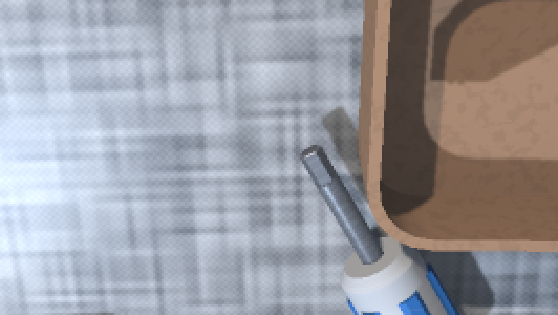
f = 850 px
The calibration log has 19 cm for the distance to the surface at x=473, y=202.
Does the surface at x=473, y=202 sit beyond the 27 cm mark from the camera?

No.

